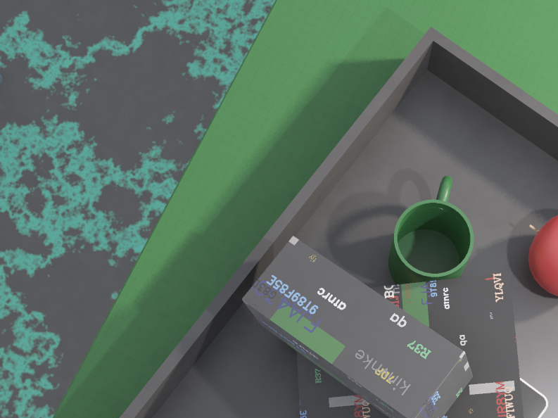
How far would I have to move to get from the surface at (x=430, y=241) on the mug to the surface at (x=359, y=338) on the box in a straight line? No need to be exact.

0.2m or so.

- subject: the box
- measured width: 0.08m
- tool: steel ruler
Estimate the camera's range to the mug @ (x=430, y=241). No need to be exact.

1.15m from the camera.

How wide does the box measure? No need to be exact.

0.08m wide.

